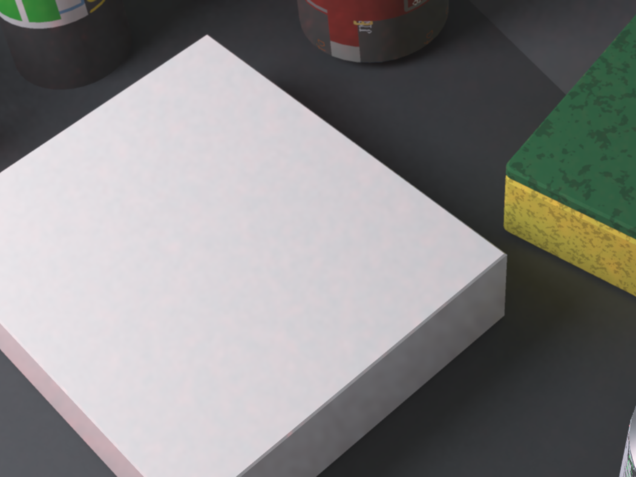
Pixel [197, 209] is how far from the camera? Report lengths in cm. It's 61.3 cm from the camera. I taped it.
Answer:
The z-distance from the camera to pixel [197, 209] is 61.3 cm.
